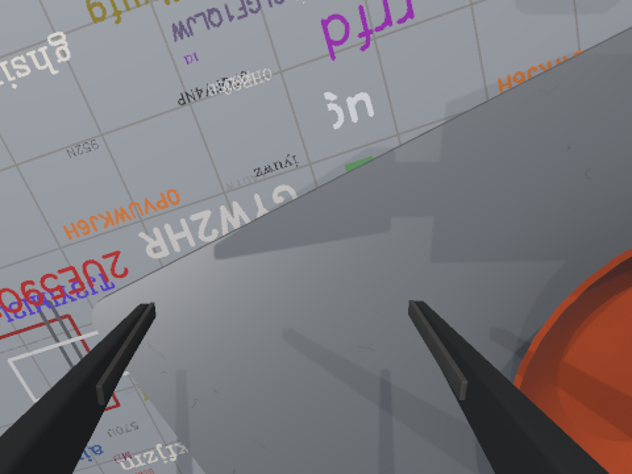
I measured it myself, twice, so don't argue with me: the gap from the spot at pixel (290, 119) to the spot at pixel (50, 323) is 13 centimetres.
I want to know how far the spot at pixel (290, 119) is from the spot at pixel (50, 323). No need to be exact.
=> 13 centimetres
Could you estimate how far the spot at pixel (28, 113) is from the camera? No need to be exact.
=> 15 centimetres
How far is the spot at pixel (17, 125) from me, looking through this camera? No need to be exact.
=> 15 centimetres
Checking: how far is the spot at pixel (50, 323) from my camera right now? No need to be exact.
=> 18 centimetres
